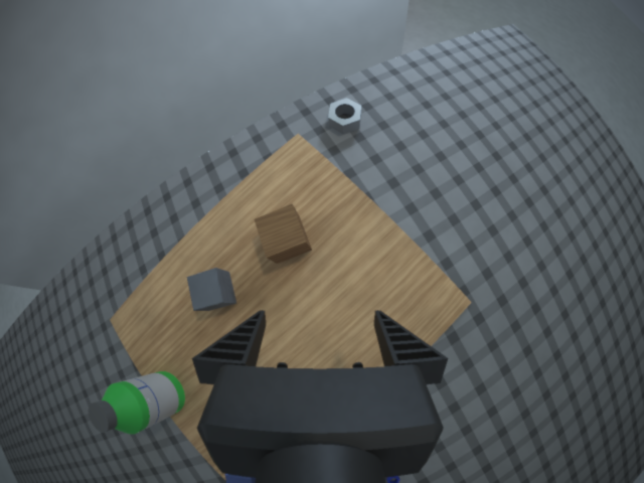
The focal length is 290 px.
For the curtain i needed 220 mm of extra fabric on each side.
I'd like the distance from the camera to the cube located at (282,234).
Somewhere near 276 mm.
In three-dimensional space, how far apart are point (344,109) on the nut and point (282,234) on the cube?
It's about 187 mm.
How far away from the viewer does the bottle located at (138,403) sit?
It's roughly 210 mm from the lens.
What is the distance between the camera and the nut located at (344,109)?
Roughly 341 mm.
